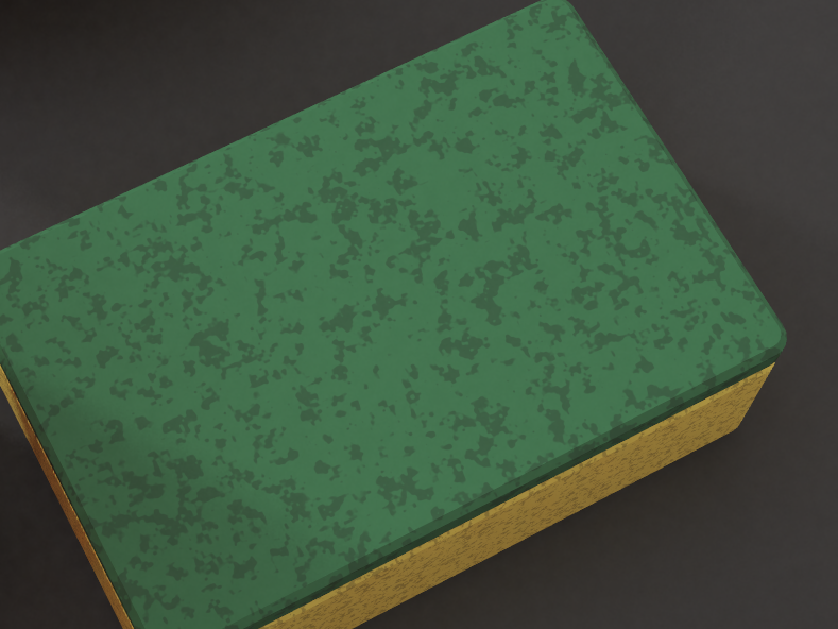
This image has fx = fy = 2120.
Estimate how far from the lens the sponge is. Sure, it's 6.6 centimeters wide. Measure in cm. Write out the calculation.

Actual span = 6.6 cm (as stated)
Opposite edges: (274, 124), (492, 555)
Span in the image = √((492 − 274)² + (555 − 124)²) = 483 px
Distance from the camera = focal length × actual span ÷ span in the image = 2120 × 6.6 ÷ 483 = 29.0 cm
